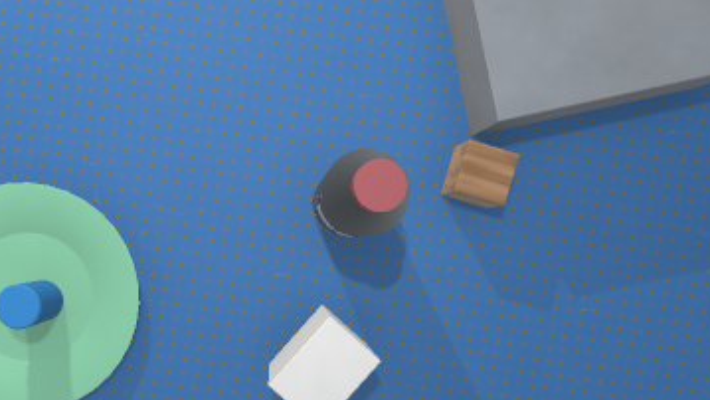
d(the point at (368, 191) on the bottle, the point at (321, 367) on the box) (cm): 15
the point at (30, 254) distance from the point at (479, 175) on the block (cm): 38
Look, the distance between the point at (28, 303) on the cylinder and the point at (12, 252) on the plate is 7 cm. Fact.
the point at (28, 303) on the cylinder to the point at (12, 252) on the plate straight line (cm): 7
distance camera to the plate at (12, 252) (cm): 46
